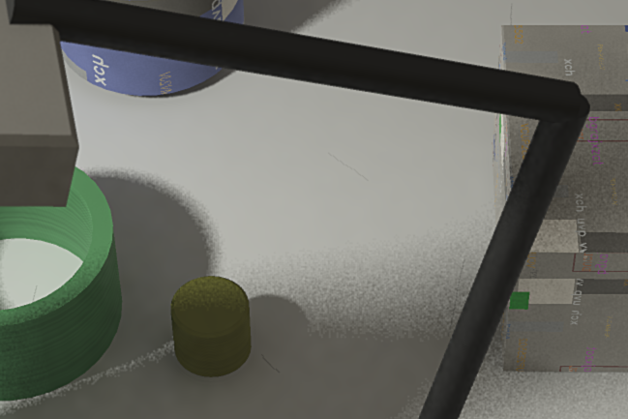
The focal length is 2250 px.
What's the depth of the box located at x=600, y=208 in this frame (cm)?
84.9
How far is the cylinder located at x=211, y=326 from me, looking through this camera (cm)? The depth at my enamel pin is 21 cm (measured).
87.4
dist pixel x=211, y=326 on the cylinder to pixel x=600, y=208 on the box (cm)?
15.7
